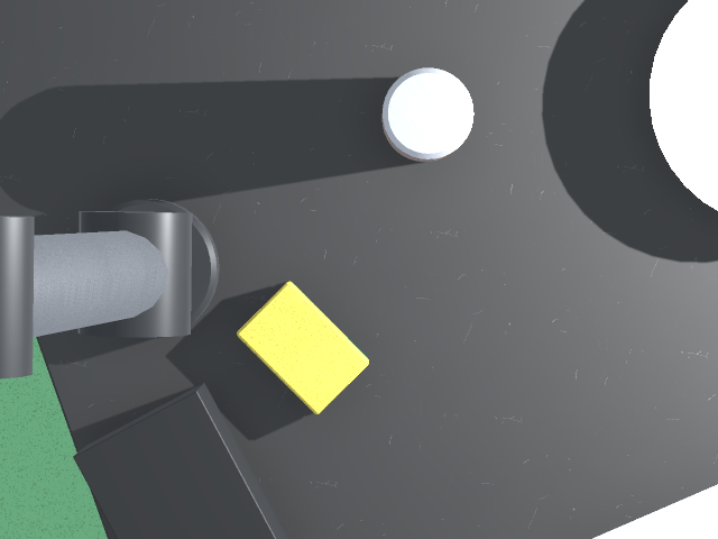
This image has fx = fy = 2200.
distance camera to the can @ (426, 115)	1.58 metres
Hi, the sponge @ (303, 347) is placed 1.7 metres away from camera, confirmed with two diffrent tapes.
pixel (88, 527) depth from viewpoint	2.44 metres
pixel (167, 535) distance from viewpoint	1.66 metres
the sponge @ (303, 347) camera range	1.7 metres
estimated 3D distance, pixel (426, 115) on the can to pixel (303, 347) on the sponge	0.22 metres
